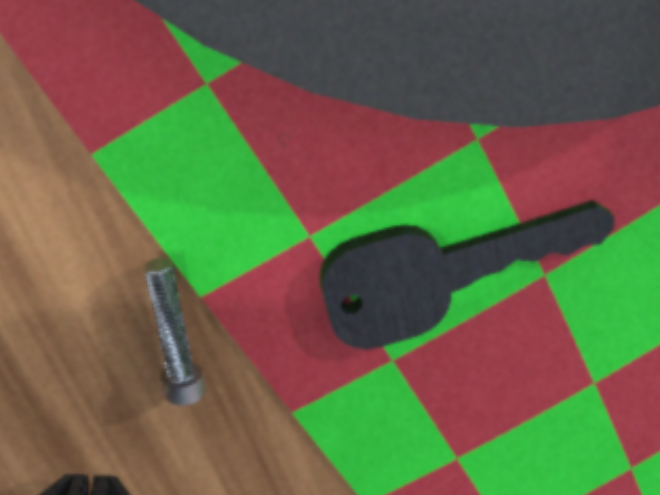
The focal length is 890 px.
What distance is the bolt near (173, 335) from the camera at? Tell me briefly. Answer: Its depth is about 0.15 meters.
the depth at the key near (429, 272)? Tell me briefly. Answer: Maybe 0.155 meters.
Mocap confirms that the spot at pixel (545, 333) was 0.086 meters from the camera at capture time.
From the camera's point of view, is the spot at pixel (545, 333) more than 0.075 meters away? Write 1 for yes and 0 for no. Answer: 1
